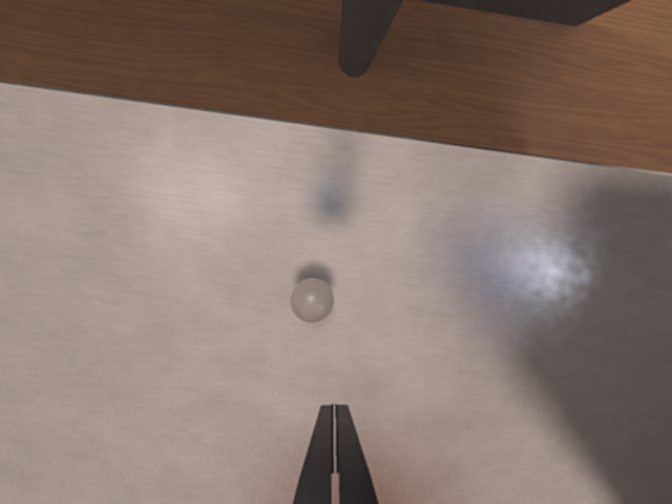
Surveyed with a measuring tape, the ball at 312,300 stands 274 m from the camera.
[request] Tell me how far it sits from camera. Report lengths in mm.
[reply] I think there's been a mix-up: it looks like 274 millimeters, not 274 m.
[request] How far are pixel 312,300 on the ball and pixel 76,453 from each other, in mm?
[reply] 396 millimeters
